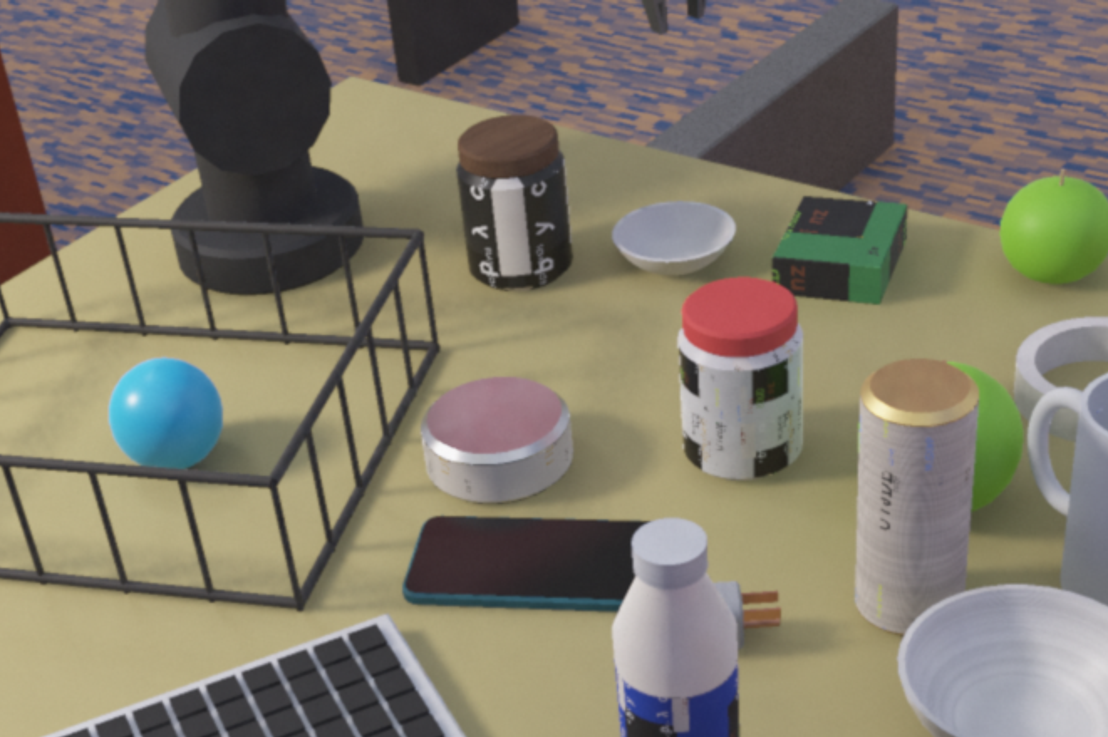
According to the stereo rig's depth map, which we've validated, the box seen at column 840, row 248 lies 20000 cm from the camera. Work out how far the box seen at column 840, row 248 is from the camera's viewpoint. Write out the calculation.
20000 cm can't be right, so I'll go by the picture.
Actual size ≈ 7.5 cm
Opposite edges: (779, 243), (899, 255)
Apparent size = √((899 - 779)² + (255 - 243)²) = 121 px
Focal length ≈ 1820 px
Depth = focal length · actual size / apparent size = 1820 · 7.5 / 121 = 112.8 cm
